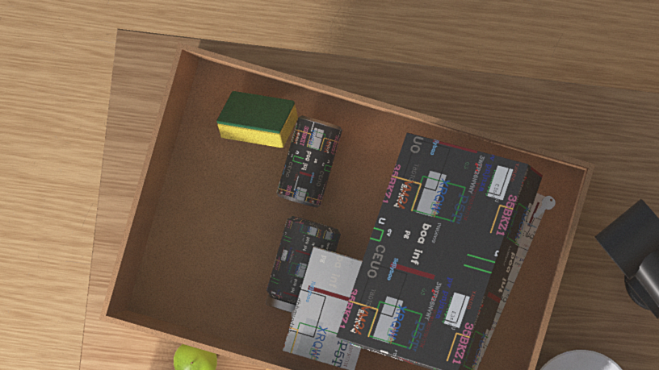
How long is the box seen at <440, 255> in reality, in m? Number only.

0.3

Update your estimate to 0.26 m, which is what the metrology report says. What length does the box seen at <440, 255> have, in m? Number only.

0.26

